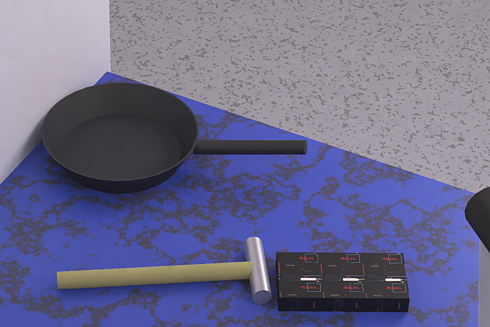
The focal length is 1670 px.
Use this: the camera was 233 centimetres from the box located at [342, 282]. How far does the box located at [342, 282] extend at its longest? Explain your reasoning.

Depth ≈ 233.0 cm, as given
Opposite edges: (276, 281), (407, 282)
Size in the image = √((407 − 276)² + (282 − 281)²) = 131 px
Actual size = depth × size in the image / focal length = 233.0 × 131 / 1670 = 18.3 cm
